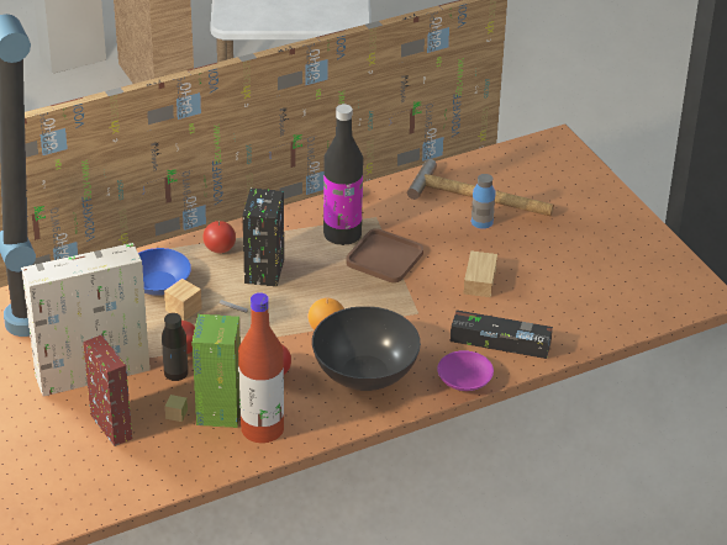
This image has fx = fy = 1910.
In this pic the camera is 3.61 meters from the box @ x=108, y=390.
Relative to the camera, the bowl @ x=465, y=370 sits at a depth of 3.88 meters.
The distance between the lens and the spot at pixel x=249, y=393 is 3.64 meters.
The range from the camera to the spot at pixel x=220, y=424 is 3.74 meters.
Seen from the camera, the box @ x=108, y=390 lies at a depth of 3.61 meters.
